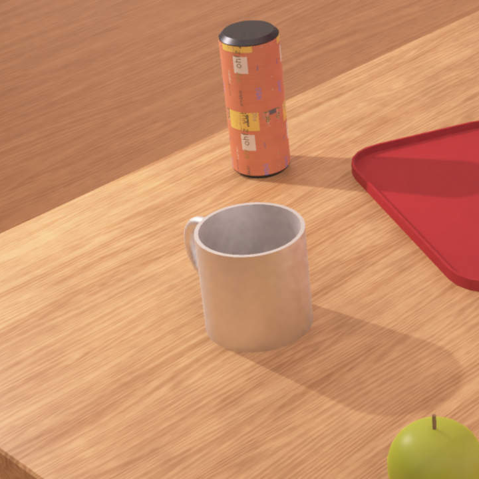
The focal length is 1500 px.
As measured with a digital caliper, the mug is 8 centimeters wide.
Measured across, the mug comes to 8 centimeters.
